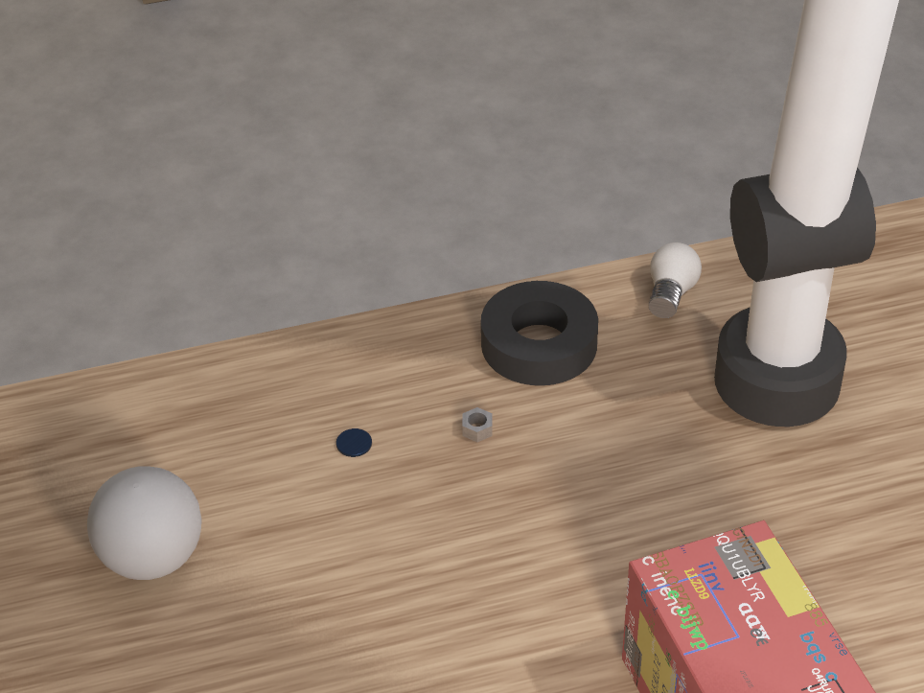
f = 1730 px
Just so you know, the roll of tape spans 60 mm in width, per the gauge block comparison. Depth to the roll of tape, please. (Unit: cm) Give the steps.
True size = 6.0 cm, as given
Edge pixels: (481, 333), (597, 333)
Size in pixels = 597 - 481 = 116 px
Depth = focal length * true size / size in pixels = 1730 * 6.0 / 116 = 89.5 cm
